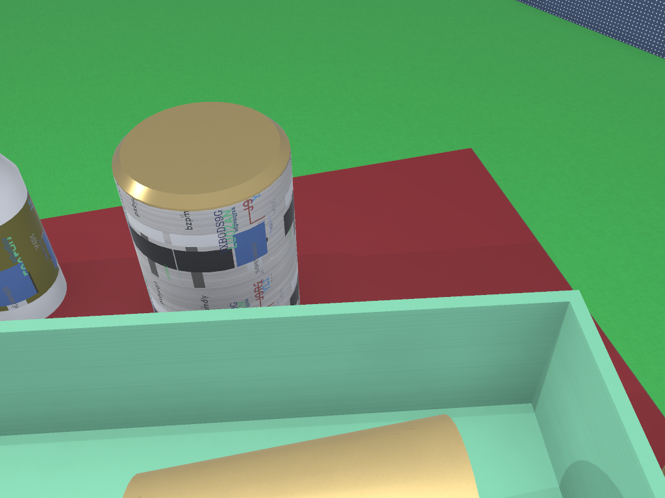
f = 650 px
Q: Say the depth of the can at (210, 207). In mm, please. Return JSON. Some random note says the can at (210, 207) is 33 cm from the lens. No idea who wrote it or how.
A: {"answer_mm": 248}
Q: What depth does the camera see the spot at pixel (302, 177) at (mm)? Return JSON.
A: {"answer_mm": 432}
